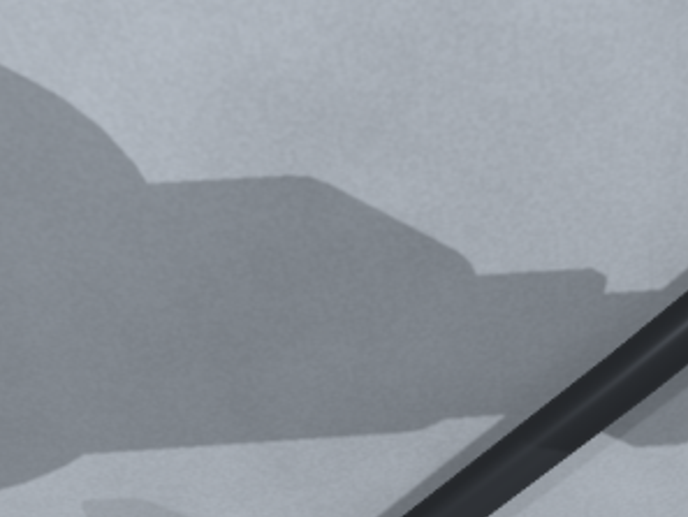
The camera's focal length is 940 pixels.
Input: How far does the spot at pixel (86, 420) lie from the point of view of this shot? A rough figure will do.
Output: around 0.12 m
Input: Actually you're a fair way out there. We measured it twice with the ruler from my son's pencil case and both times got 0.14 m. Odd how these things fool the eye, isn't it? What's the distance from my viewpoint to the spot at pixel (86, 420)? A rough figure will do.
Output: 0.14 m
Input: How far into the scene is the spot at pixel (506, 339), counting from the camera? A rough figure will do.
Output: around 0.13 m
